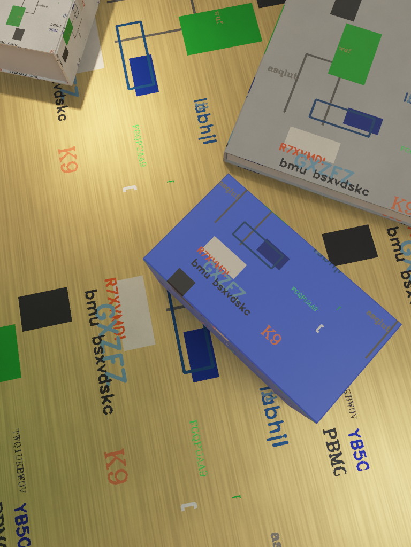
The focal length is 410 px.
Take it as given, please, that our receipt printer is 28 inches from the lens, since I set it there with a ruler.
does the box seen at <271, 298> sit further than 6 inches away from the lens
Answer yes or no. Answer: yes
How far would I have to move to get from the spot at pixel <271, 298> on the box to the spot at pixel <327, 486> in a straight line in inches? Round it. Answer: approximately 6 inches
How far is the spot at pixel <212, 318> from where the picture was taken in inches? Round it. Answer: approximately 8 inches
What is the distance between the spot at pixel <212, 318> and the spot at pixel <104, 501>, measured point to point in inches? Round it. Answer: approximately 6 inches
